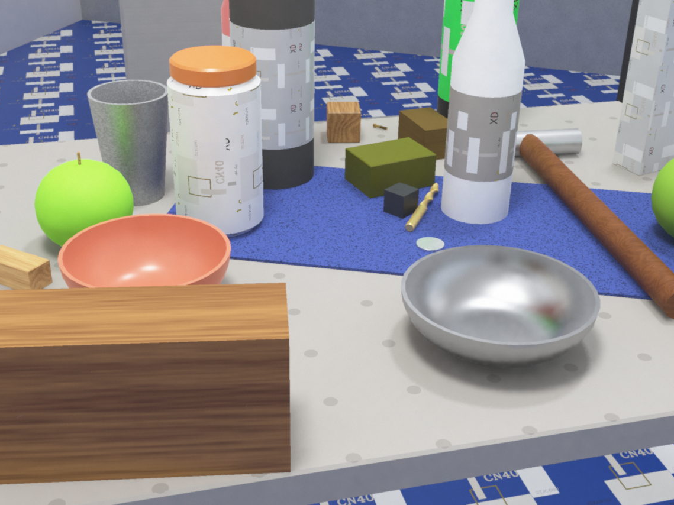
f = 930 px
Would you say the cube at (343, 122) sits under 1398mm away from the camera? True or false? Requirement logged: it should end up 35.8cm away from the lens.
True

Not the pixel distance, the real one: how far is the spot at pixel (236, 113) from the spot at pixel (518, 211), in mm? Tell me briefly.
That's roughly 273mm.

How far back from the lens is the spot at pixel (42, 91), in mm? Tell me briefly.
Somewhere near 3508mm.

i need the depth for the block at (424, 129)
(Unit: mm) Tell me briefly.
The block at (424, 129) sits about 933mm away.

